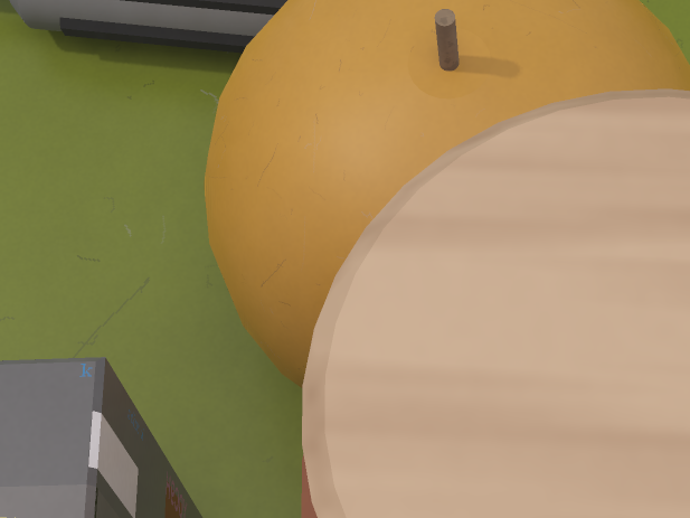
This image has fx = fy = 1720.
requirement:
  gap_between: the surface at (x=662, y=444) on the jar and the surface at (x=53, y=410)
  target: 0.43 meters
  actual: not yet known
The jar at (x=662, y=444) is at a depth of 0.126 meters.
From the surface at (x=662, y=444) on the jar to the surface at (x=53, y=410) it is 0.076 meters.
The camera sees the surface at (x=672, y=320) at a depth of 0.131 meters.
